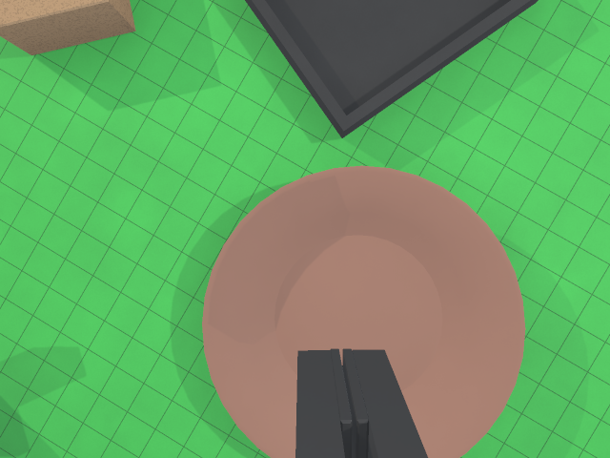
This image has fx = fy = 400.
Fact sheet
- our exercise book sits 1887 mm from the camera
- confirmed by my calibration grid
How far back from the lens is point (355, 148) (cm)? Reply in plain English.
That's 24.9 centimetres.

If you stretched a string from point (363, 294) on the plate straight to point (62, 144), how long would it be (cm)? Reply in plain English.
That's roughly 21.6 centimetres.

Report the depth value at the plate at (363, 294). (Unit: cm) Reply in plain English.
It's 24.4 centimetres away.

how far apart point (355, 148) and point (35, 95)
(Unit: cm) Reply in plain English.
That's roughly 21.1 centimetres.

